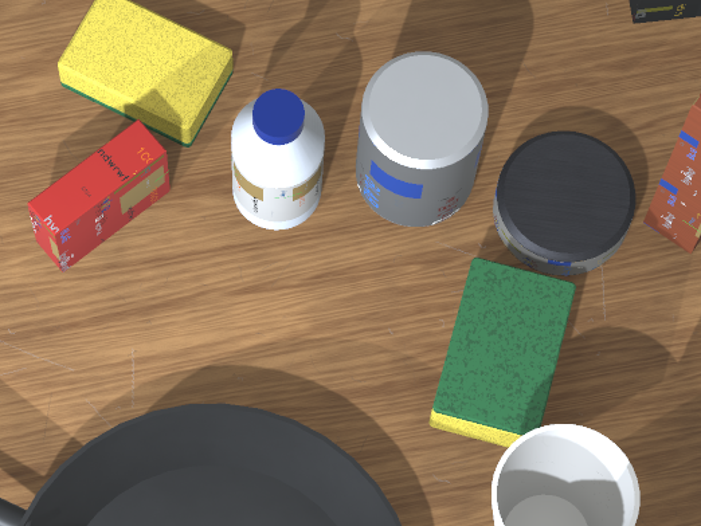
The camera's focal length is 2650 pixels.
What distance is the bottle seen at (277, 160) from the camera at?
1.54 m, roughly.

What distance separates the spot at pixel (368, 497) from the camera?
Roughly 1.54 m.

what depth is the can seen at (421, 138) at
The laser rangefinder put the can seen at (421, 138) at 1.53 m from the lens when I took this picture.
The depth is 1.53 m.

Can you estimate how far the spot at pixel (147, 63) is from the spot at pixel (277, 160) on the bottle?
I get 0.14 m.

